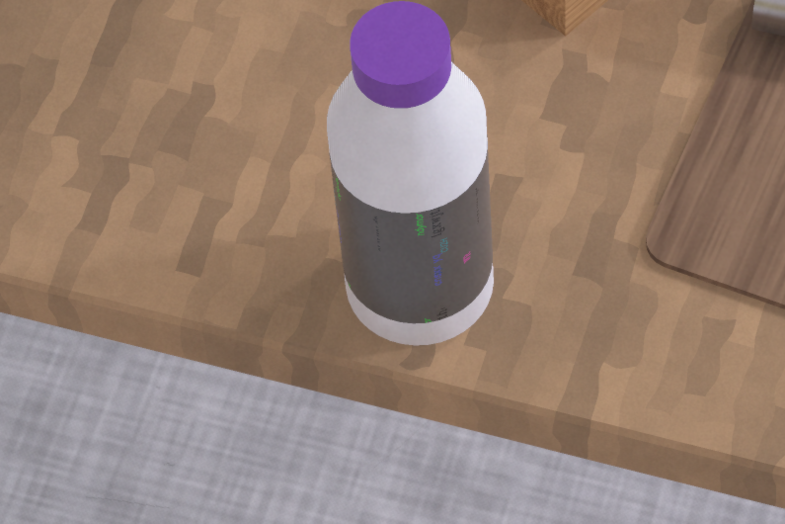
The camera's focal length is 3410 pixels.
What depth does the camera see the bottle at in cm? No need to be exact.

Depth: 104 cm.

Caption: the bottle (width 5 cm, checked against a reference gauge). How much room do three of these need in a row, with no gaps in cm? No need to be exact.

Going by the figure you gave, it's 15 cm.

